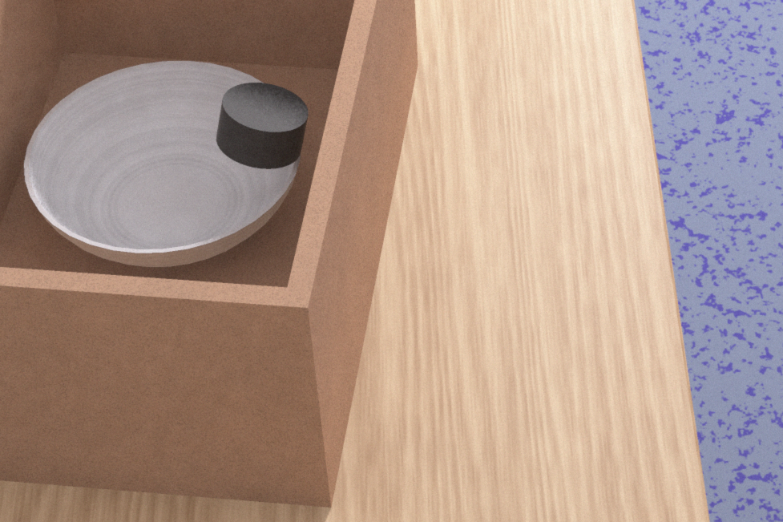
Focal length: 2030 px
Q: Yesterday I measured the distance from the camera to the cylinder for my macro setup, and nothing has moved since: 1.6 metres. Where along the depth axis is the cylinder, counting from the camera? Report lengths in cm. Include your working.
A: Depth = 160.0 cm (as stated)
So the depth is 160.0 cm.
